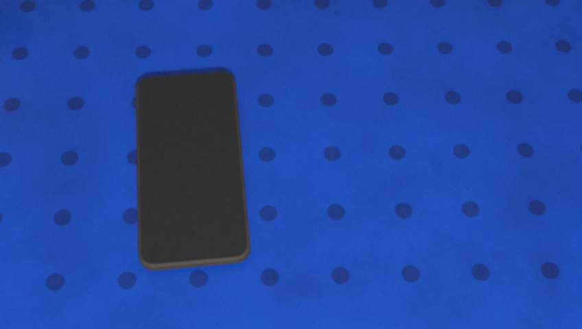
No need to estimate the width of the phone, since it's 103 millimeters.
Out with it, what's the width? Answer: No need to estimate: it's 103 millimeters.
